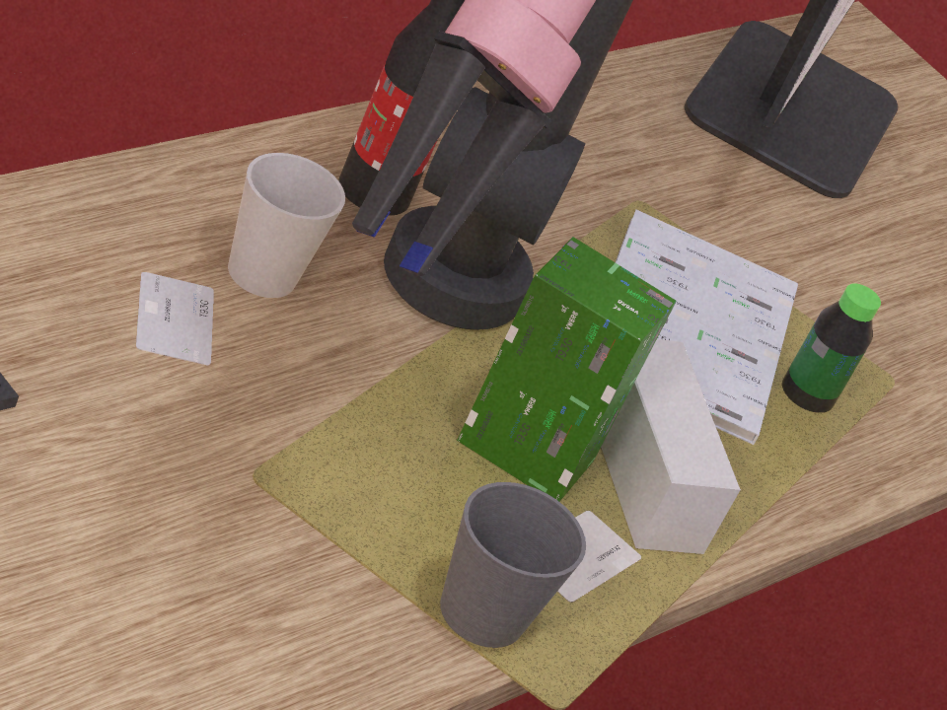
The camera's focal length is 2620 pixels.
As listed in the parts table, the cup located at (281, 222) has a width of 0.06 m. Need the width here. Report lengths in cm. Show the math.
True size = 6.0 cm (from the question)
Answer: 6.0 cm
